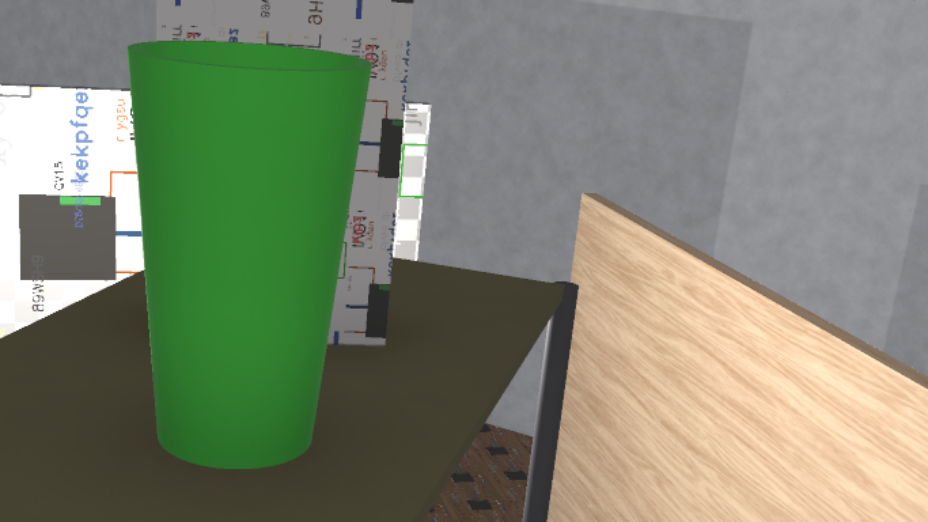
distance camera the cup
296 millimetres.

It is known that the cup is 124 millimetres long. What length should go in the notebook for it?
124 millimetres.

